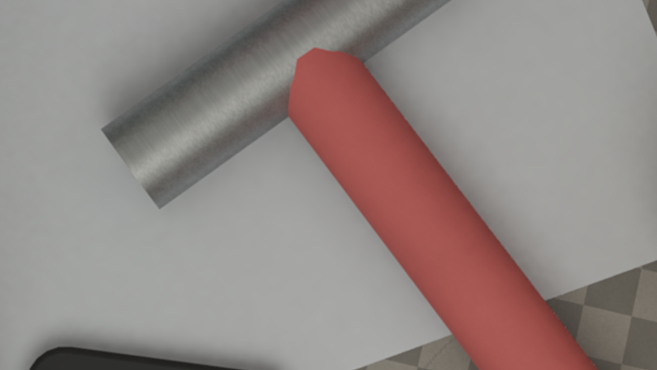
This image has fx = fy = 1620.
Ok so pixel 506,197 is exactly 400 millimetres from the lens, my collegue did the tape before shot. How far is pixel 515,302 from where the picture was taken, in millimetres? 372 millimetres
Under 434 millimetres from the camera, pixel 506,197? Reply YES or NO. YES
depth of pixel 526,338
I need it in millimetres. 370 millimetres
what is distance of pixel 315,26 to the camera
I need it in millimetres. 385 millimetres
